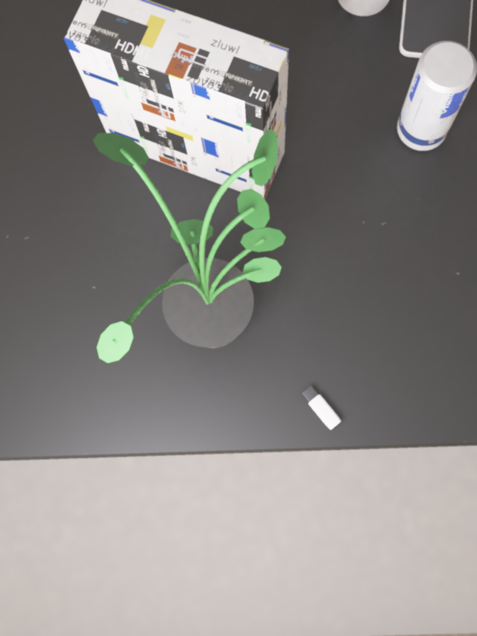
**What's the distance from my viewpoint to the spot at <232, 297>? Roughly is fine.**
76 cm

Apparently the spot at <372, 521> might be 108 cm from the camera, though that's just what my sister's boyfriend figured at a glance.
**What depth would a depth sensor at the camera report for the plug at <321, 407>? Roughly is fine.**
80 cm

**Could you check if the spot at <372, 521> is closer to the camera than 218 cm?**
yep

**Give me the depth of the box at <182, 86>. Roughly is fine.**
67 cm

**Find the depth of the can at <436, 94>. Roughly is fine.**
74 cm

